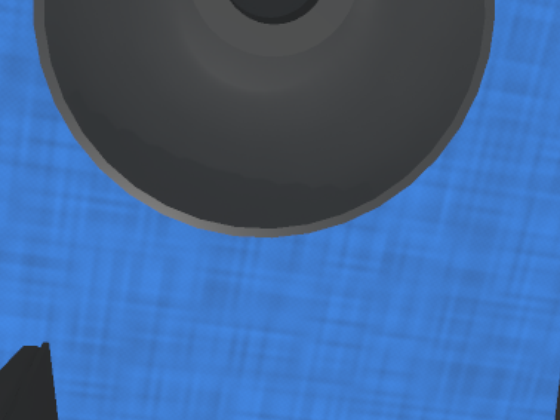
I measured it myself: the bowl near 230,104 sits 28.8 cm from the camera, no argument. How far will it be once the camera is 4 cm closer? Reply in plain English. It works out to 24.8 cm.
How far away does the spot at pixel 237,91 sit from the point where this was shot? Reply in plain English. Depth: 28.7 cm.
